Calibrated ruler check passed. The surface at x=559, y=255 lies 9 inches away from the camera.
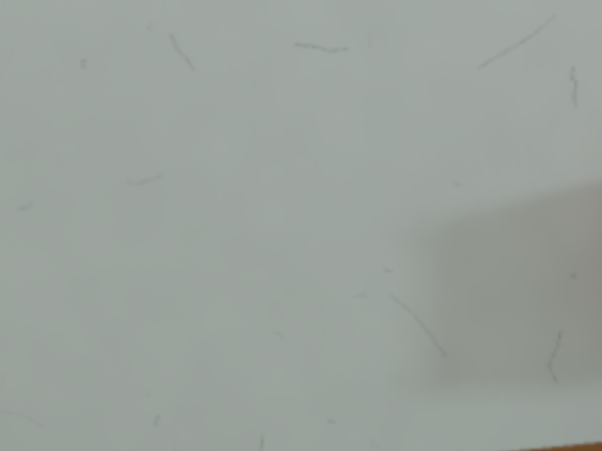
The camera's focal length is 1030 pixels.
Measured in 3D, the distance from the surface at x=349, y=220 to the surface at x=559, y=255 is 2 inches.
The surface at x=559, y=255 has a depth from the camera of 9 inches.
